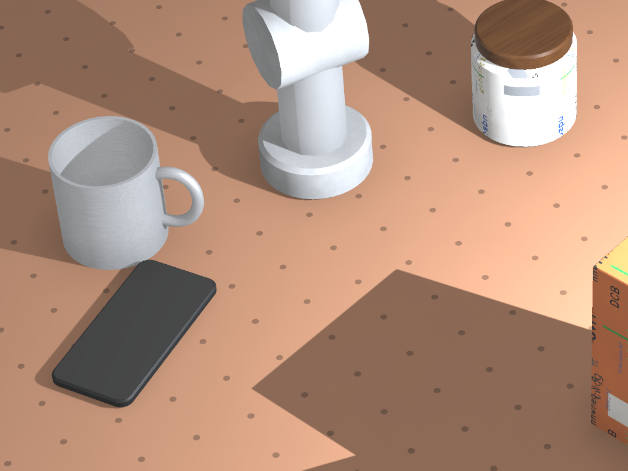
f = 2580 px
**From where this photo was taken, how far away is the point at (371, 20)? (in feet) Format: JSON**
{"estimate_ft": 7.7}

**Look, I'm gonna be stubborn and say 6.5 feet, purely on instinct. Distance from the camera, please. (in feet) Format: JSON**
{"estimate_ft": 7.7}

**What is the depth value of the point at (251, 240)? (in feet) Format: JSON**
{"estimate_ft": 7.1}

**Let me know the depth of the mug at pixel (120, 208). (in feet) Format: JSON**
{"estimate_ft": 6.9}

